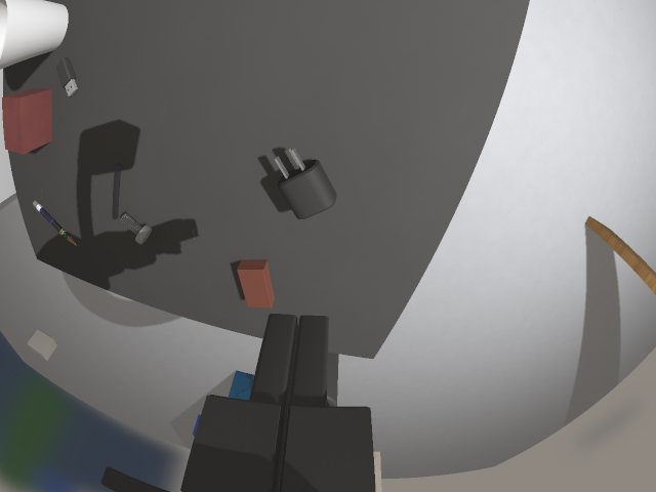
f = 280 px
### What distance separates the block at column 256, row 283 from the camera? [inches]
9.7 inches

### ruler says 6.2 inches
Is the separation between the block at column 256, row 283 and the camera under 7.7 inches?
yep

